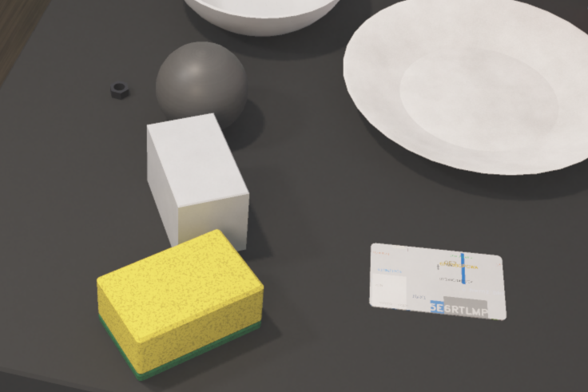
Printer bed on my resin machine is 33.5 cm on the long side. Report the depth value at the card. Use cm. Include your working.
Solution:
Actual size ≈ 8.5 cm
Opposite edges: (370, 274), (503, 288)
Size in pixels = √((503 − 370)² + (288 − 274)²) = 134 px
Focal length ≈ 1260 px
Distance = focal length × actual size ÷ size in pixels = 1260 × 8.5 ÷ 134 = 79.9 cm
